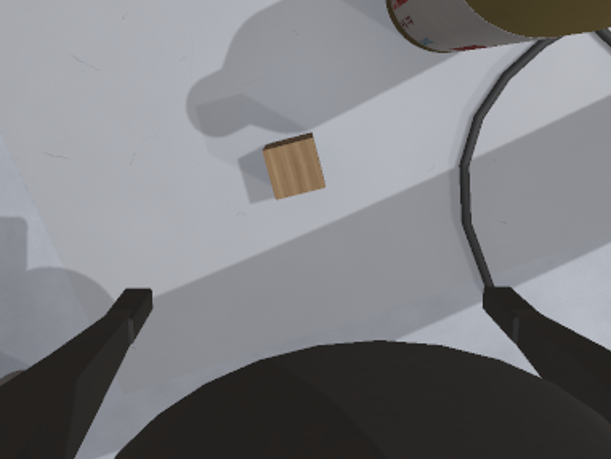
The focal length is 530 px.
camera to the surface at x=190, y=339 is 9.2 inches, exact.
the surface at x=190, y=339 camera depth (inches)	9.2
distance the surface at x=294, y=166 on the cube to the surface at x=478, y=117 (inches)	2.9
